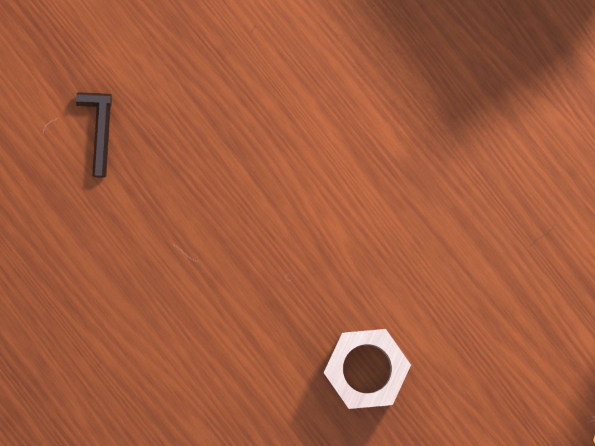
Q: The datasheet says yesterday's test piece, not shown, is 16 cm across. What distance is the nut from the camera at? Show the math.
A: Physical size: about 3.7 cm
Opposite edges: (323, 372), (410, 365)
Apparent size = sqrt((410 - 323)^2 + (372 - 365)^2) = 87 px
Focal length: about 1530 px
Depth = focal length * physical size / apparent size = 1530 * 3.7 / 87 = 65.1 cm
